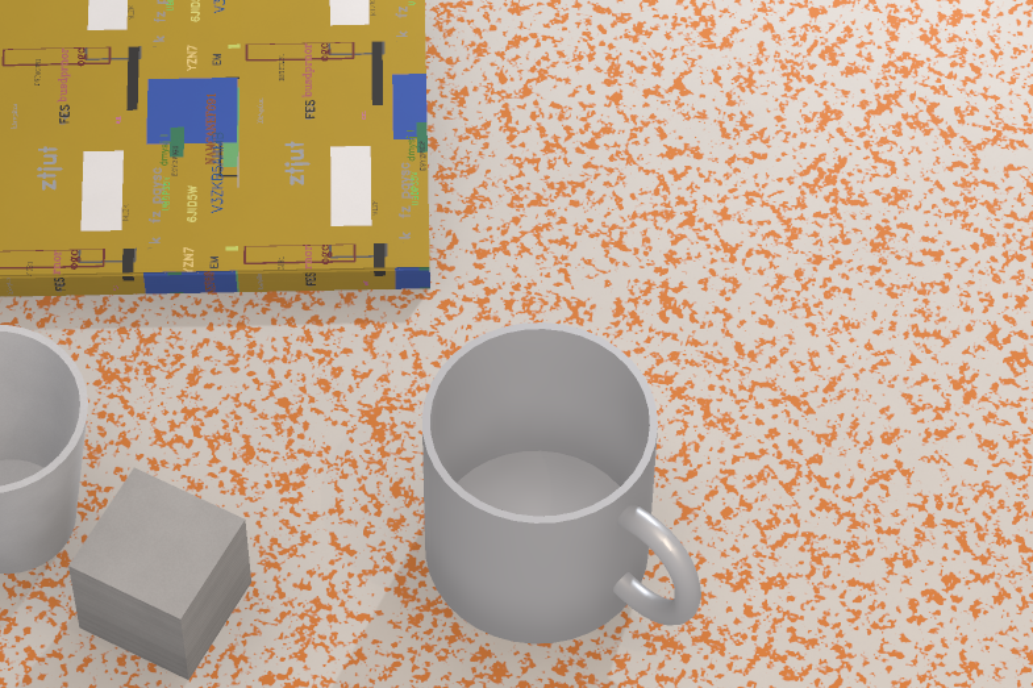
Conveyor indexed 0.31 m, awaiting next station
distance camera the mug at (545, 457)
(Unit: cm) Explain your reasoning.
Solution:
True size ≈ 12.6 cm
Edges: (527, 324), (572, 639)
Size in pixels = √((572 − 527)² + (639 − 324)²) = 318 px
Focal length ≈ 4050 px
Depth = focal length × true size / size in pixels = 4050 × 12.6 / 318 = 160.5 cm
